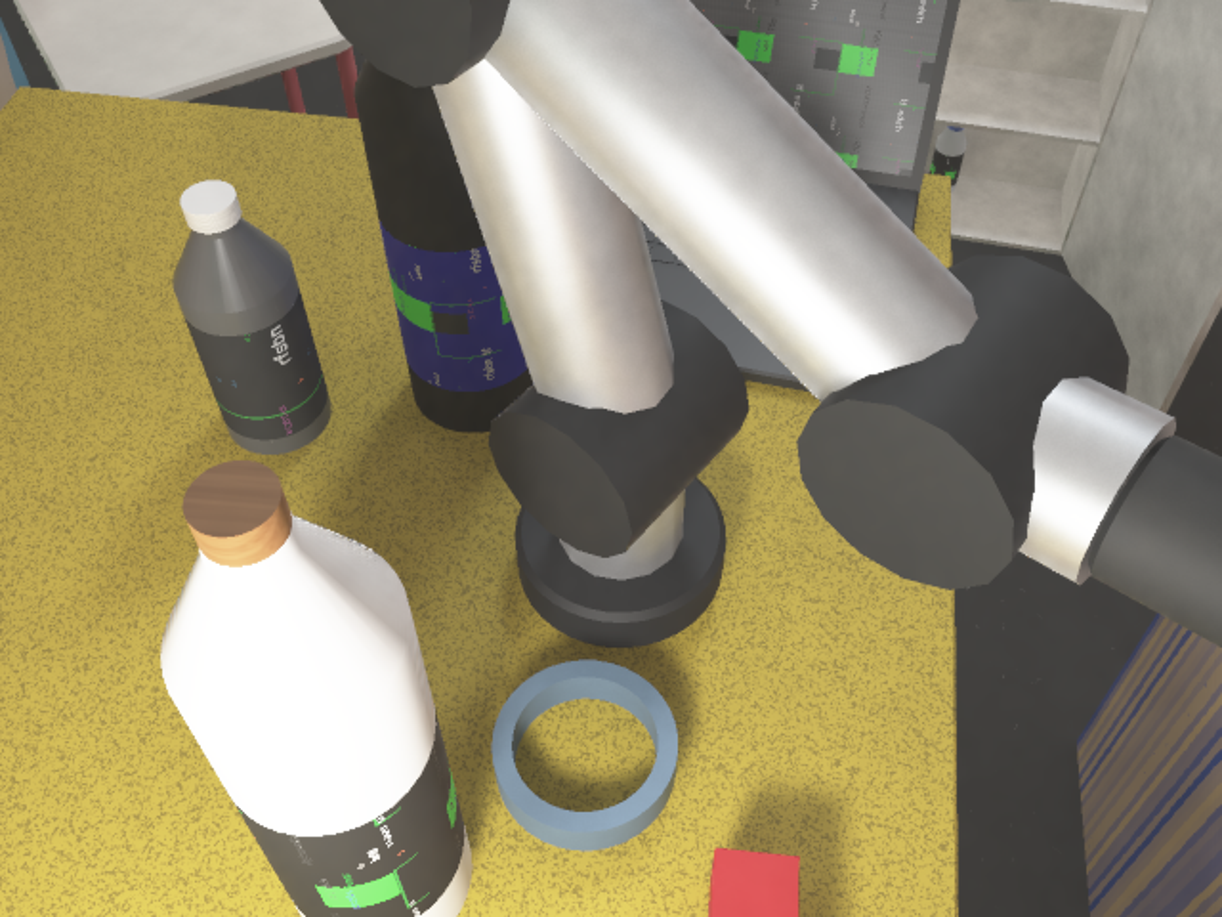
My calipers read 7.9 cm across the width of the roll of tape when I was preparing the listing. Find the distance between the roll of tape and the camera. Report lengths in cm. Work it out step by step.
True size = 7.9 cm (as stated)
Endpoints: (493, 755), (676, 755)
Apparent size = 676 - 493 = 183 px
Focal length: about 1230 px
Distance = focal length * true size / apparent size = 1230 * 7.9 / 183 = 53.1 cm
